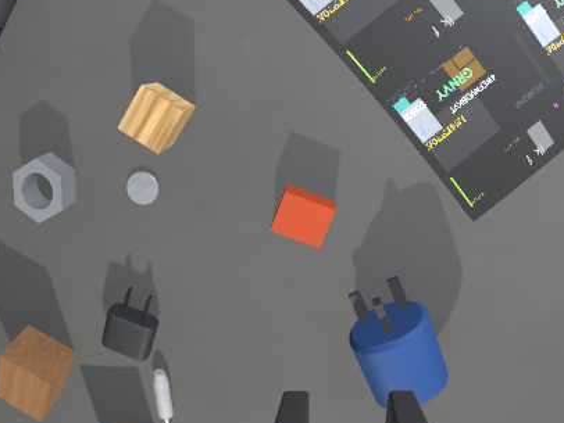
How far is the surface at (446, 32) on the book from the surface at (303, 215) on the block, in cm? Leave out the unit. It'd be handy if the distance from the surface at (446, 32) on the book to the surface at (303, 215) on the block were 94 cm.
11.3

